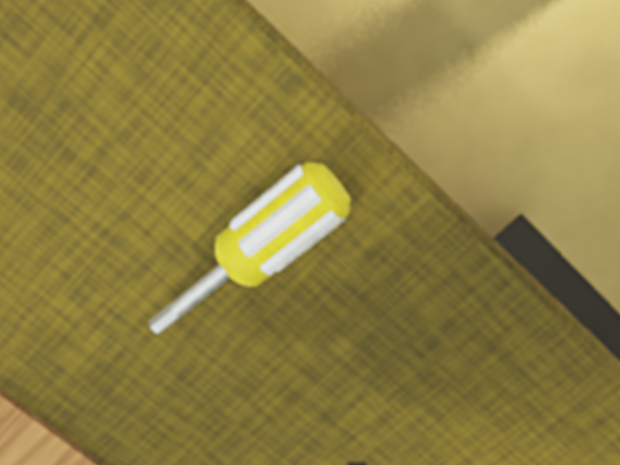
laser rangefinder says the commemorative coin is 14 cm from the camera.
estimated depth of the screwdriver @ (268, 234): 19 cm
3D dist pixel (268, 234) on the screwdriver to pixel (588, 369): 13 cm
